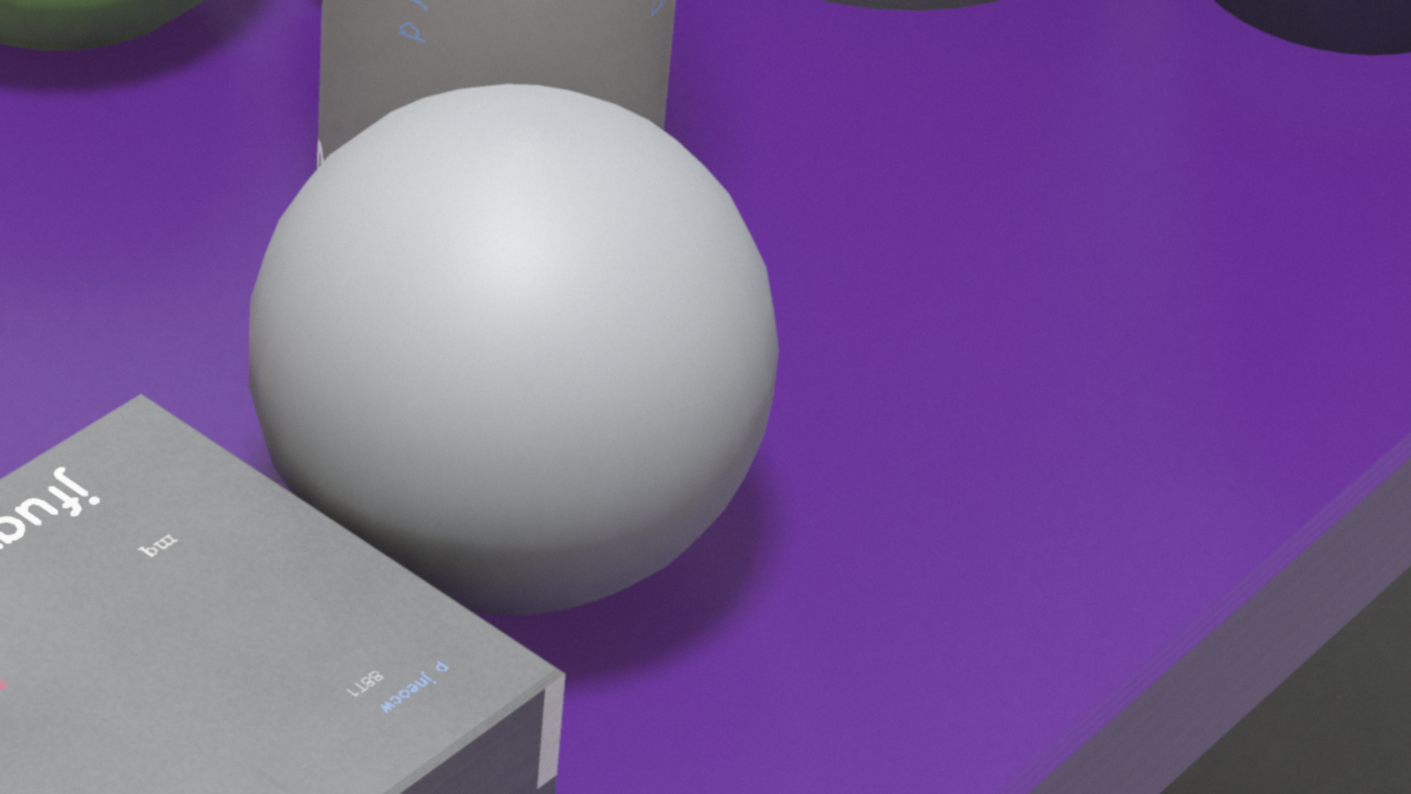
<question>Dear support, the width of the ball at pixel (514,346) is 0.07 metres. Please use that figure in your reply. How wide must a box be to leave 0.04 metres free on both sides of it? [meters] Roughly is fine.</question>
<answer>0.15</answer>
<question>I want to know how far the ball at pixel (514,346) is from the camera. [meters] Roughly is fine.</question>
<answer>0.55</answer>
